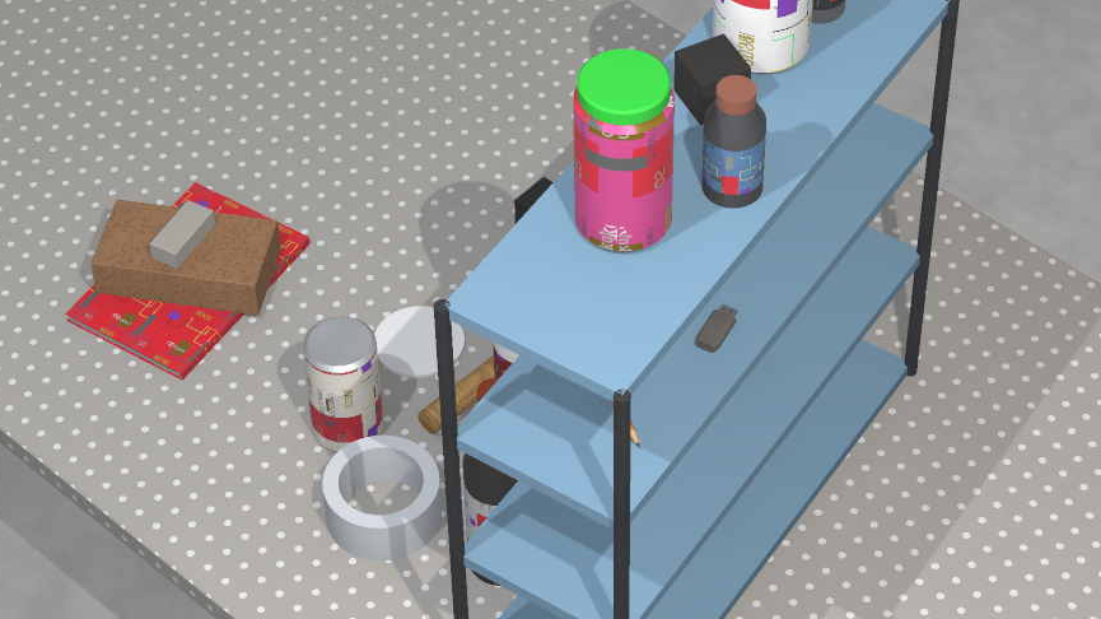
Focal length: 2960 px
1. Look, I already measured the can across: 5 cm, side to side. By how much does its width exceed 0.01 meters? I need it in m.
0.04 meters
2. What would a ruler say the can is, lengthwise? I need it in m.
0.09 meters
